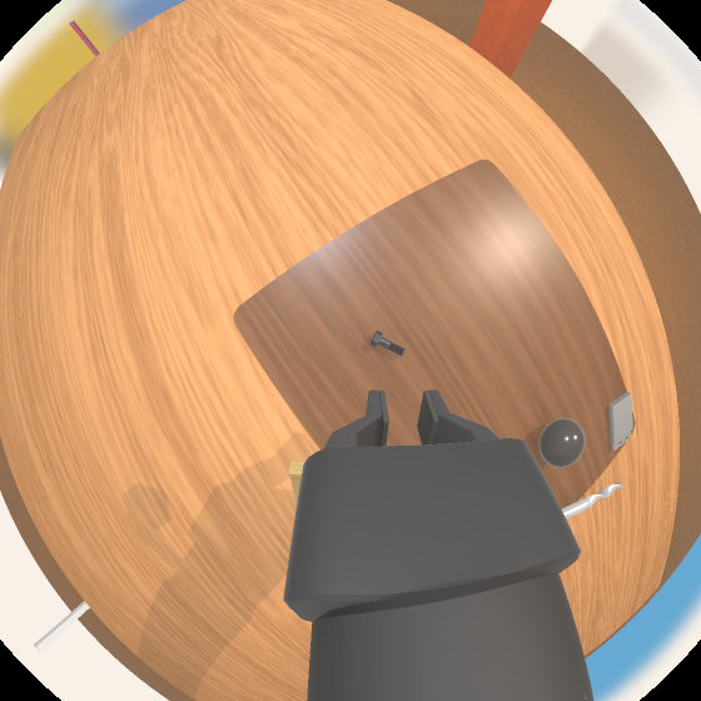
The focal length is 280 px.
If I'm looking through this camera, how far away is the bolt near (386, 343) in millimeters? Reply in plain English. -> About 187 mm.
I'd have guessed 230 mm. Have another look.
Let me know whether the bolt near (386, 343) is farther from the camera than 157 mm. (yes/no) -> Yes
